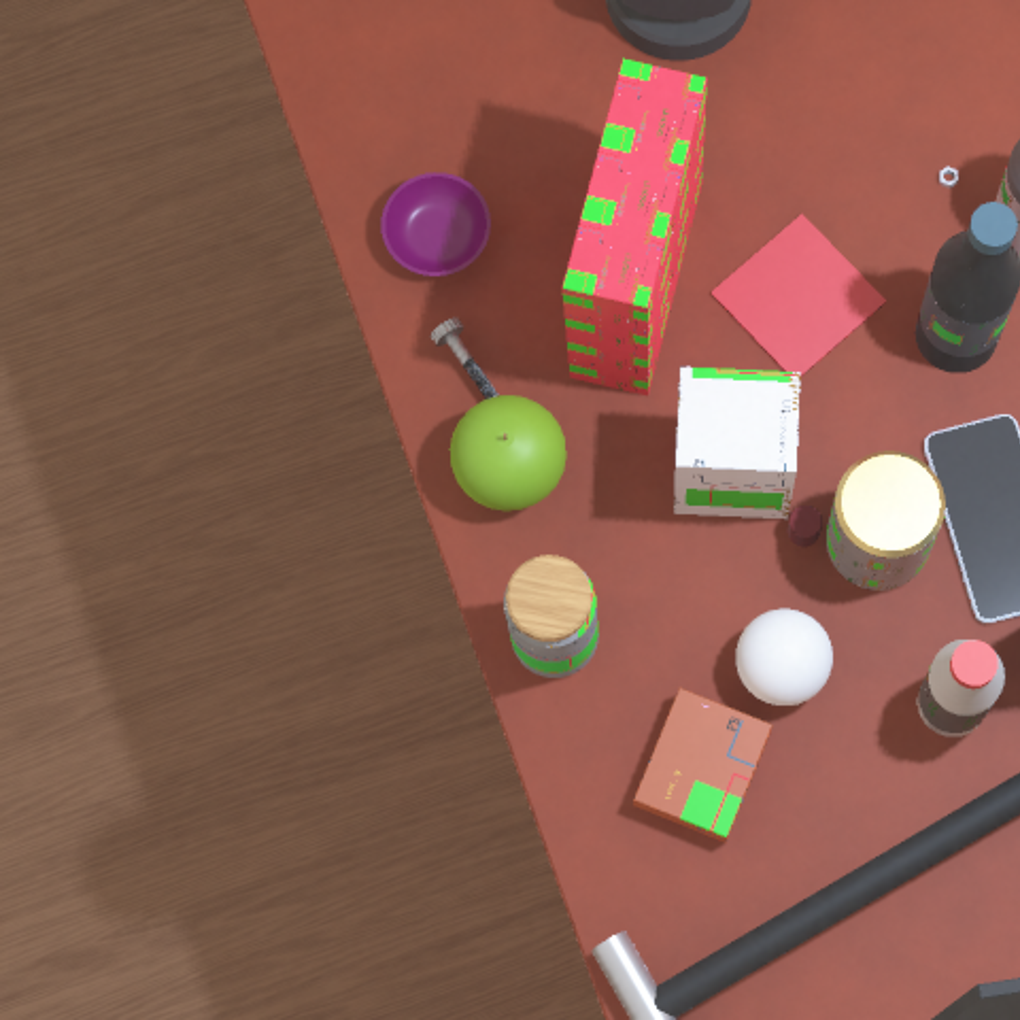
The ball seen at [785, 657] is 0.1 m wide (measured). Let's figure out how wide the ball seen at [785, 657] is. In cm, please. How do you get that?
Actual span ~ 10.0 cm, as given
So the width is 10.0 cm.
